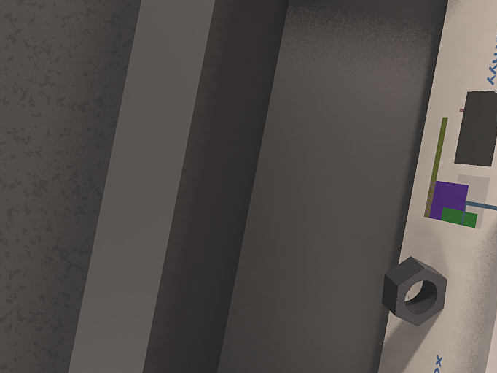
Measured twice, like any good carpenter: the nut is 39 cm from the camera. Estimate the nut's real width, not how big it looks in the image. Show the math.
Depth ≈ 39.0 cm (your figure)
Edge pixels: (384, 276), (443, 306)
Span in pixels = sqrt((443 - 384)^2 + (306 - 276)^2) = 66 px
Focal length ≈ 1050 px
True span = depth * span in pixels / focal length = 39.0 * 66 / 1050 = 2.5 cm
